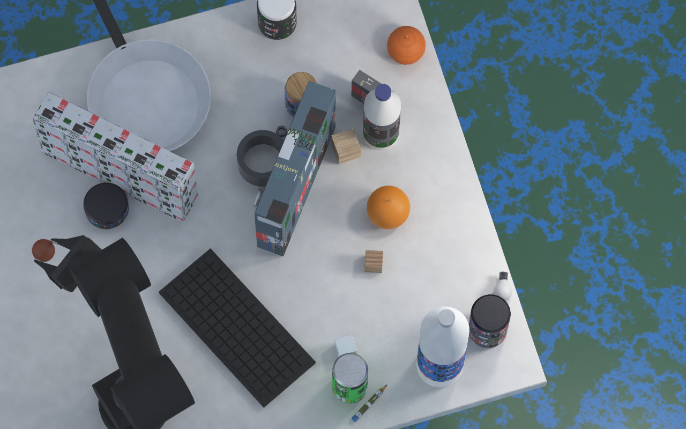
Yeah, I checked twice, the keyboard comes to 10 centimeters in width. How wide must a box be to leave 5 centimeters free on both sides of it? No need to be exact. It works out to 20 centimeters.
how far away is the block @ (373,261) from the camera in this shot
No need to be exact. 393 centimeters from the camera.
